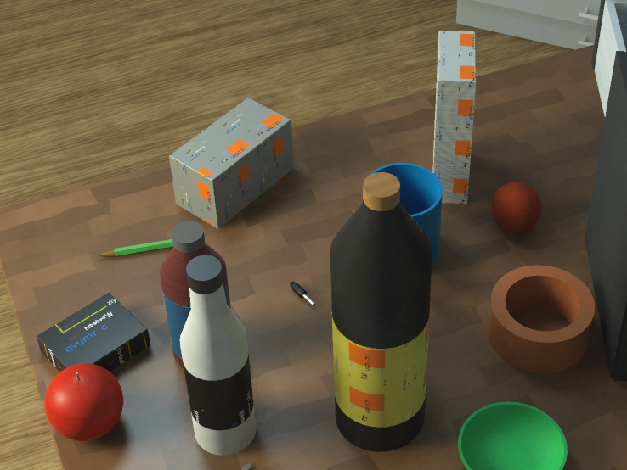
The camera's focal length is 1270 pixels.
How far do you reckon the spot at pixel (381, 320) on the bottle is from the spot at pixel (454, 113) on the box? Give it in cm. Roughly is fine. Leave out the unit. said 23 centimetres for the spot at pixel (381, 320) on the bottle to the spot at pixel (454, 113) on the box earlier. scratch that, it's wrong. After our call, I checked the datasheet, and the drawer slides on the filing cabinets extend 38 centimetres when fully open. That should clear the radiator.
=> 36
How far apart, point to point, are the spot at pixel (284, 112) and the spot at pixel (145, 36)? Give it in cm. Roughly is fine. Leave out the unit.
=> 45
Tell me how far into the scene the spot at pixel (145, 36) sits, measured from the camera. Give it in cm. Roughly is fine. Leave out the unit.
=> 307
